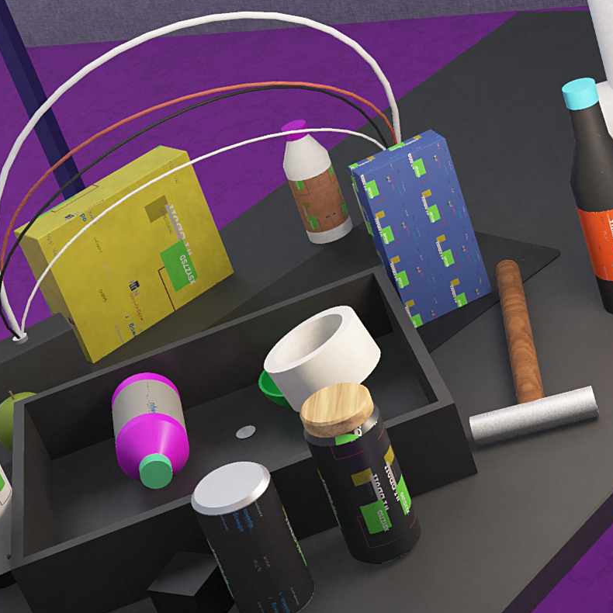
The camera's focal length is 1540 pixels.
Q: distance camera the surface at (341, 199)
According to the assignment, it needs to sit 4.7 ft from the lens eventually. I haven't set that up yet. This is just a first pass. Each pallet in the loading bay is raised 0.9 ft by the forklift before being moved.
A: 6 ft
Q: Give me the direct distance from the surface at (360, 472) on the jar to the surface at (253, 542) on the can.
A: 0.3 ft
